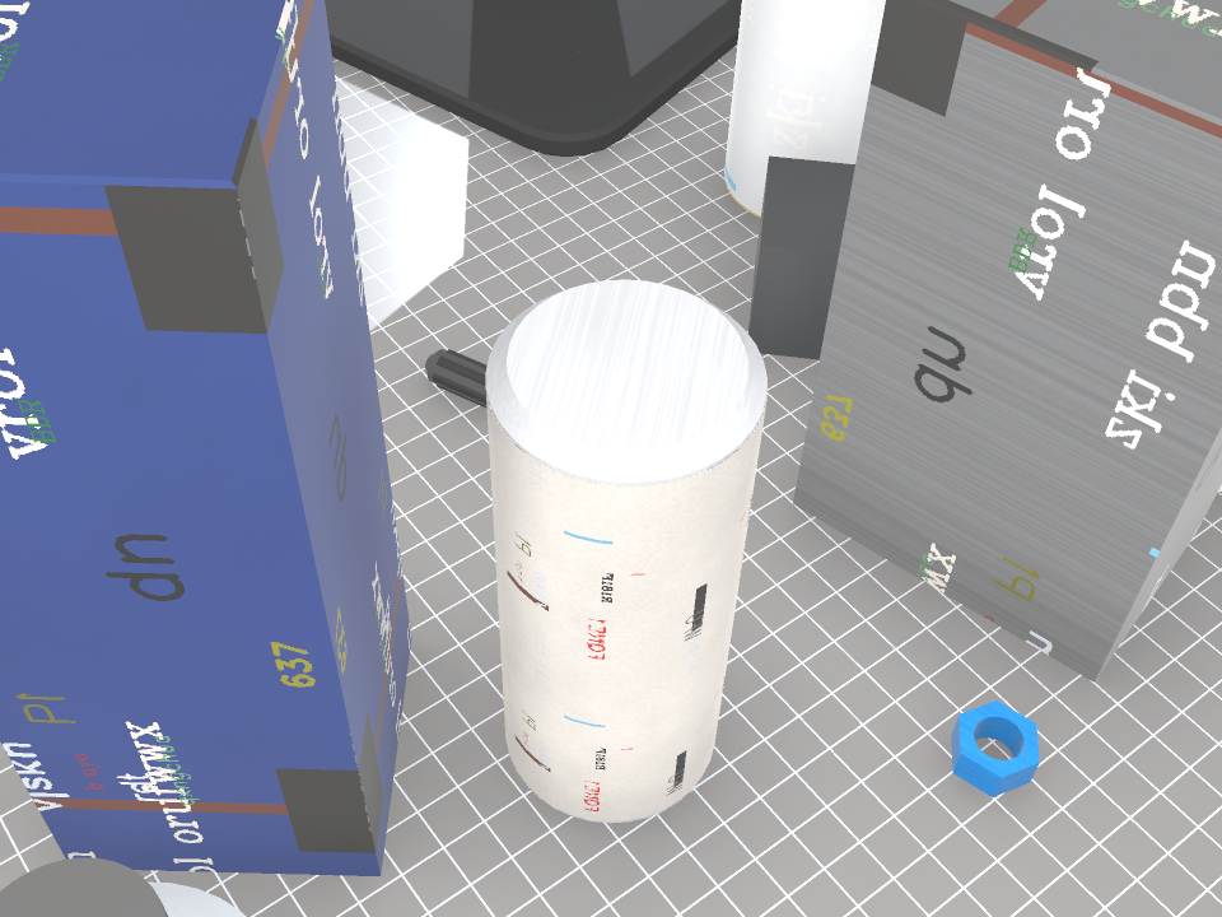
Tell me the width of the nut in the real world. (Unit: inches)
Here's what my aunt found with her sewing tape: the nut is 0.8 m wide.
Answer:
I think there's been a mix-up: it looks like 0.8 in, not 0.8 m.
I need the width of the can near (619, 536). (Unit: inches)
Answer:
~2 in
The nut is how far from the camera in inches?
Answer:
~14.5 in
